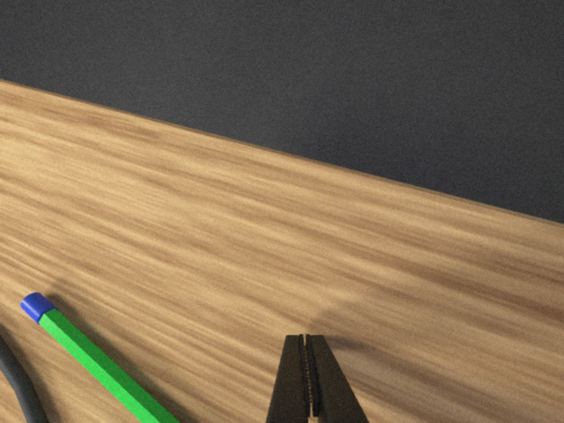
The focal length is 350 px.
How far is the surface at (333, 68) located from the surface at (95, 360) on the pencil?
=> 105 cm
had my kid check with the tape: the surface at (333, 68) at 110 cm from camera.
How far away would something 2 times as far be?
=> Going by the figure you gave, it's 220 cm.
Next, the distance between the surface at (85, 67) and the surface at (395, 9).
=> I get 118.1 cm.
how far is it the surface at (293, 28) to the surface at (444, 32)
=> Straight line: 46.9 cm.
